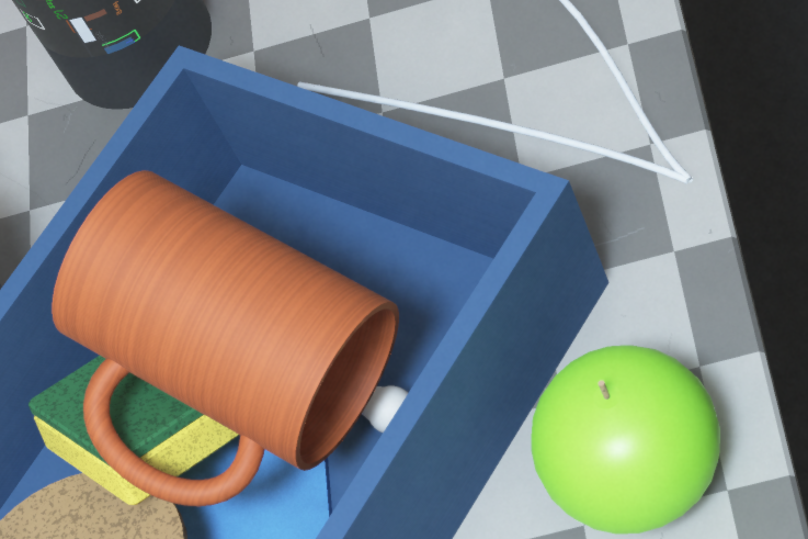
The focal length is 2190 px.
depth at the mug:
804 millimeters.
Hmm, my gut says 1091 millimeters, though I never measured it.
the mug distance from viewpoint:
804 millimeters.
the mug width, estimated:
126 millimeters.
